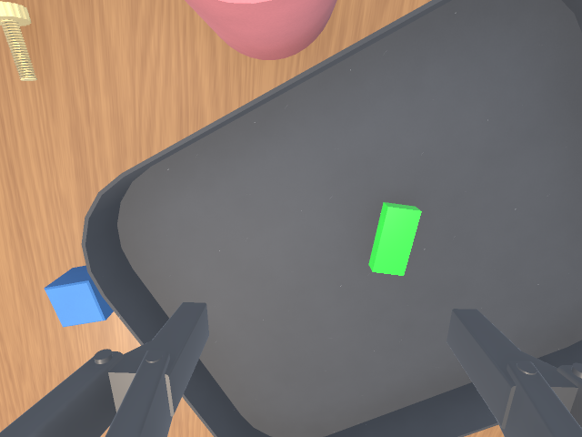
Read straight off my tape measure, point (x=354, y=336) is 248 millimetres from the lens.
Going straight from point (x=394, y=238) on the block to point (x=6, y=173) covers 259 millimetres.
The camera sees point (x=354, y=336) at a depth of 248 millimetres.
